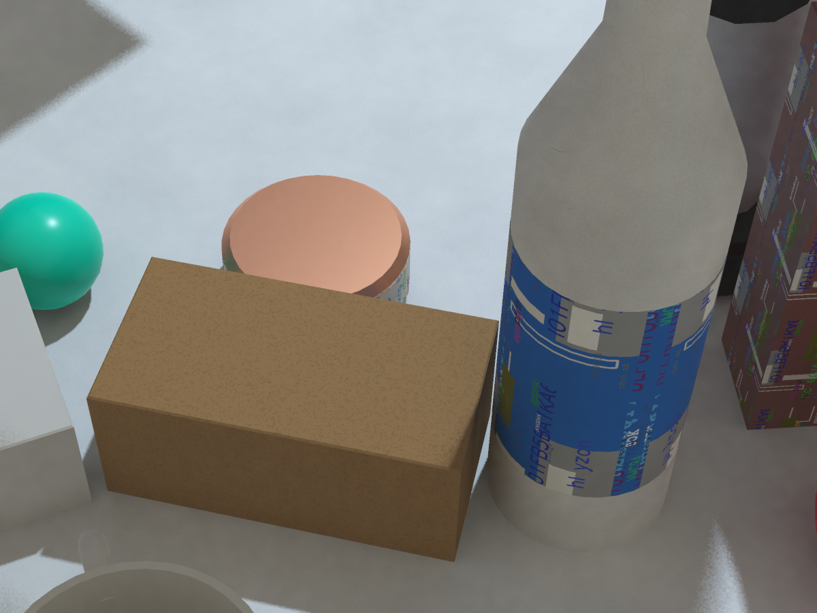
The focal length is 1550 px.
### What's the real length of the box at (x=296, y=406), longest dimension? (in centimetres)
15.5

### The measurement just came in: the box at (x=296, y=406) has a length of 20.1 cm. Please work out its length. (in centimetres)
20.1

